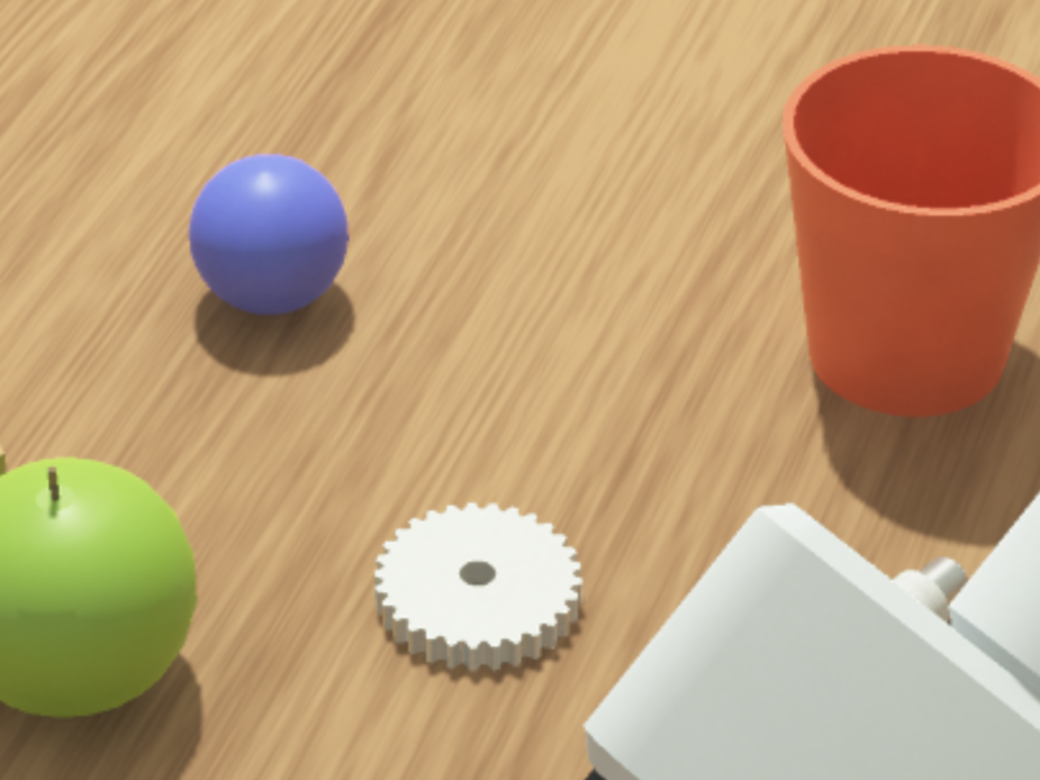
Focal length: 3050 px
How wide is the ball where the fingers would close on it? 4.9 cm
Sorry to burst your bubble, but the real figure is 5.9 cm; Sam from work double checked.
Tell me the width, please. 5.9 cm
